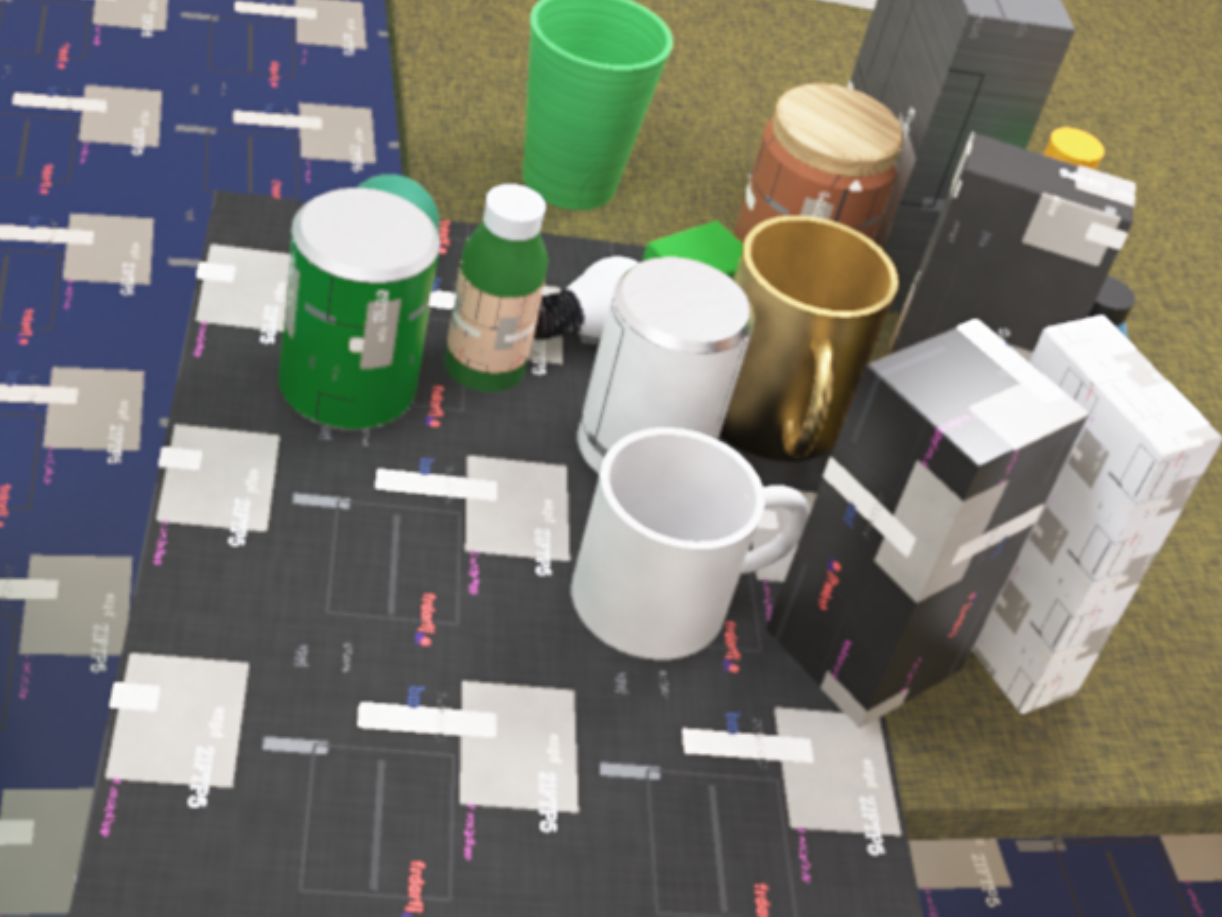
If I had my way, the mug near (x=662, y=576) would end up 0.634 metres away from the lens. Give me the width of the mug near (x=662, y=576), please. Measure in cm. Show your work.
Distance from the camera ≈ 85.7 cm
Edges: (595, 498), (734, 588)
Size in the image = √((734 − 595)² + (588 − 498)²) = 166 px
Focal length ≈ 1800 px
Physical size = distance from the camera × size in the image / focal length = 85.7 × 166 / 1800 = 7.9 cm
